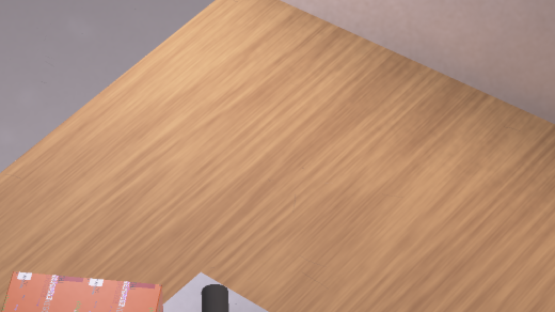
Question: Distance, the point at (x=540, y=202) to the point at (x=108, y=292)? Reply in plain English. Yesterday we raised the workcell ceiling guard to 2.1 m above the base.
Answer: About 0.44 m.

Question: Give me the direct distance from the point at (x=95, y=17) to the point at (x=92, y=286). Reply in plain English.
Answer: Close to 1.81 m.

